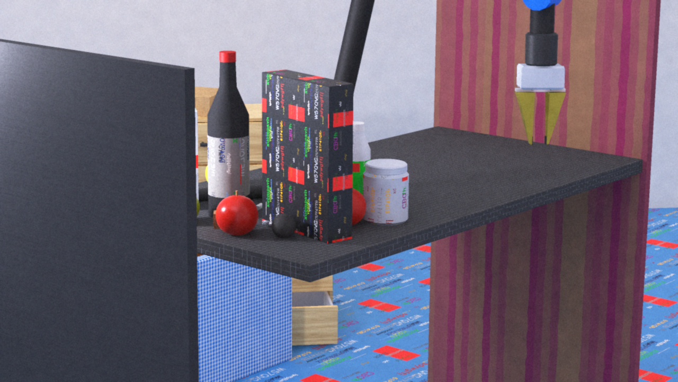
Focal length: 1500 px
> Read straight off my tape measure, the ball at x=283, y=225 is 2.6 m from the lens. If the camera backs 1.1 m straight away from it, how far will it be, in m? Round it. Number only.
3.7
